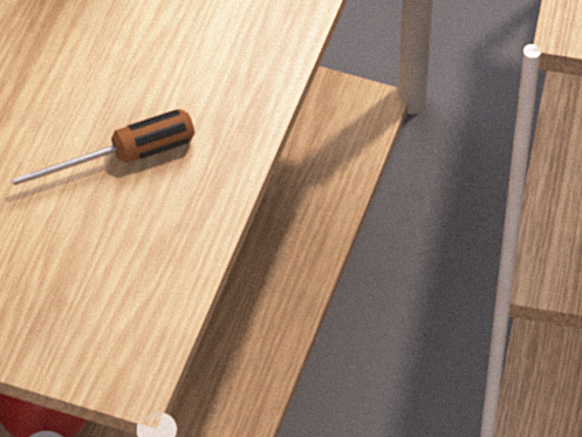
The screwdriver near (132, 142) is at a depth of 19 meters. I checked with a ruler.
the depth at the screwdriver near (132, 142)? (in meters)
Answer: About 1.42 meters, going by the photo. Is 19 meters a typo?
